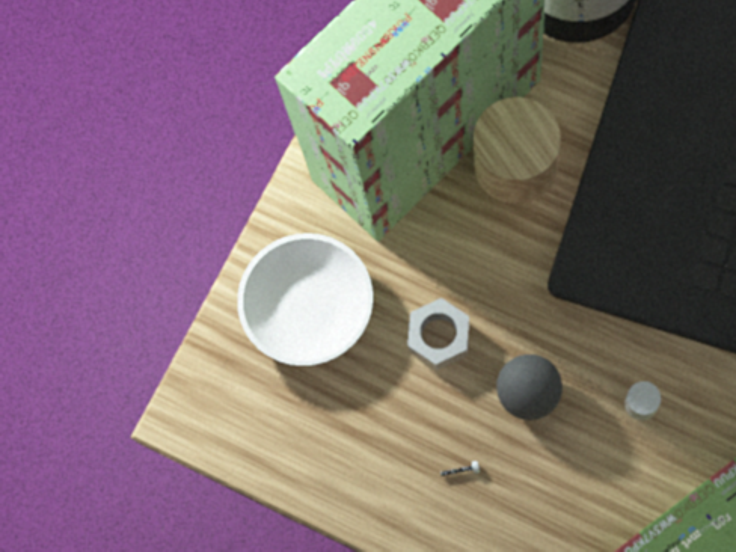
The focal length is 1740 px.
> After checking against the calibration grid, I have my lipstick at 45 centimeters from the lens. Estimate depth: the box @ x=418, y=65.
99.7 centimeters
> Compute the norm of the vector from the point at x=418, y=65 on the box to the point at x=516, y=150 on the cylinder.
15.9 centimeters
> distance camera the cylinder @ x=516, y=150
113.8 centimeters
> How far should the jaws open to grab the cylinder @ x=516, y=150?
5.5 centimeters
